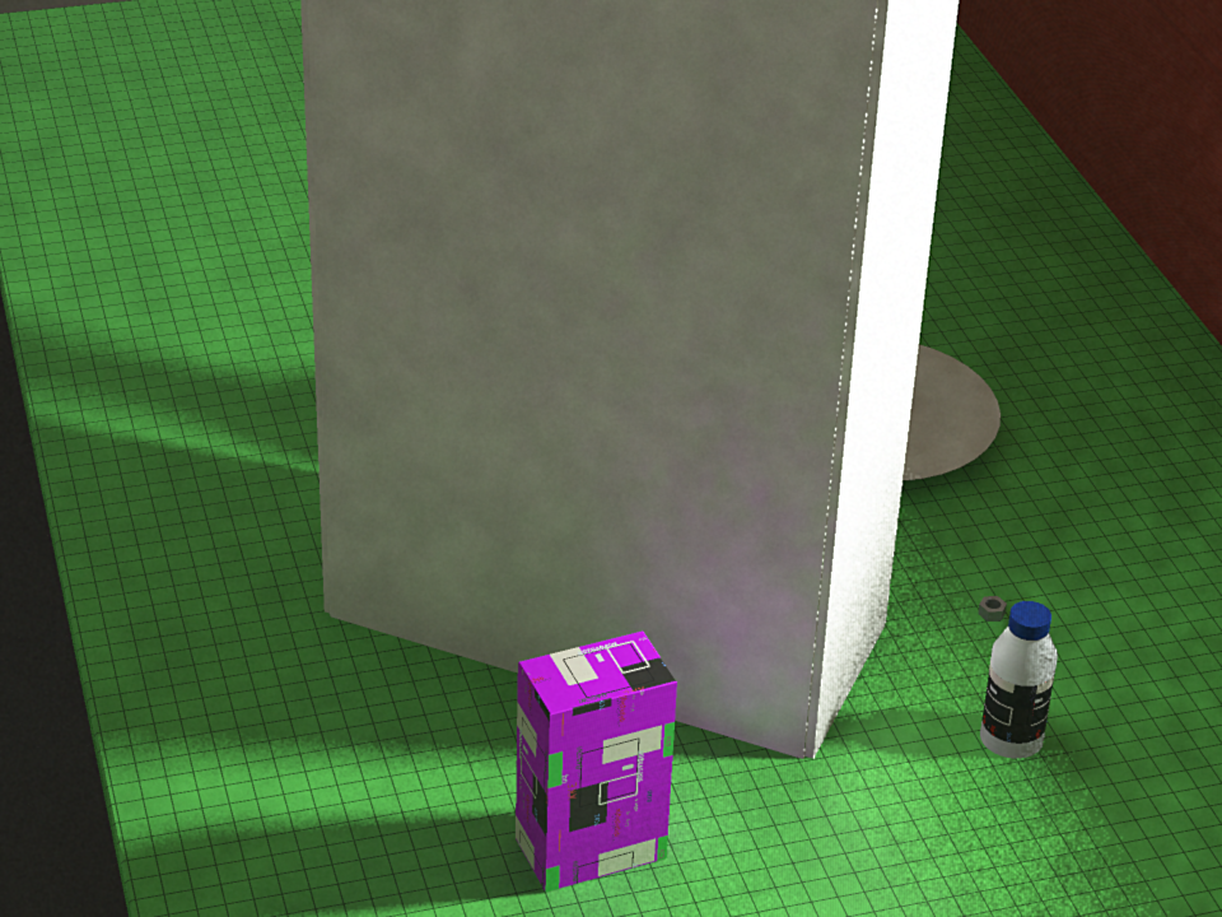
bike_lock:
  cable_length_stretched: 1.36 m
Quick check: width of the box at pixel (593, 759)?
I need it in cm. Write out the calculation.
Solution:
Distance from the camera ≈ 192.1 cm
Endpoints: (517, 760), (671, 762)
Size in pixels = √((671 − 517)² + (762 − 760)²) = 154 px
Focal length ≈ 2780 px
Physical size = distance from the camera × size in pixels ÷ focal length = 192.1 × 154 ÷ 2780 = 10.6 cm
